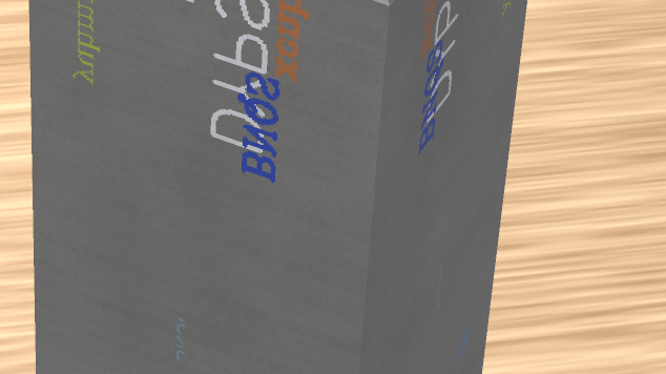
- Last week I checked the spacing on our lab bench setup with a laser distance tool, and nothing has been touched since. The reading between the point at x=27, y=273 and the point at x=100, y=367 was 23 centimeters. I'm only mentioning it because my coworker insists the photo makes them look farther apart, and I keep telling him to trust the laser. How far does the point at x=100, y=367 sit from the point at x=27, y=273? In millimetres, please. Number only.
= 230
